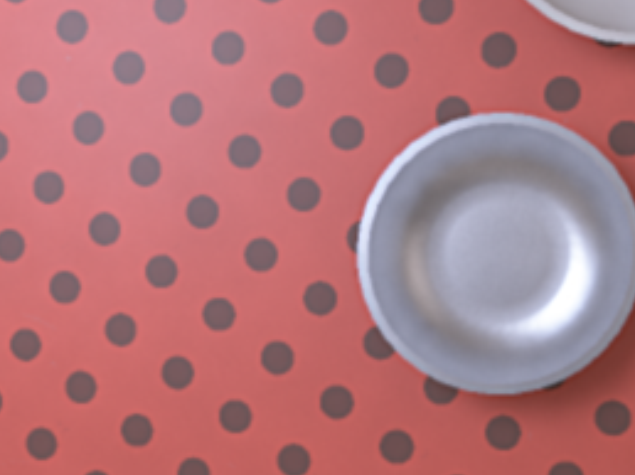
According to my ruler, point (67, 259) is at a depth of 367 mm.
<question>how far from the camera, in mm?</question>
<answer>367</answer>
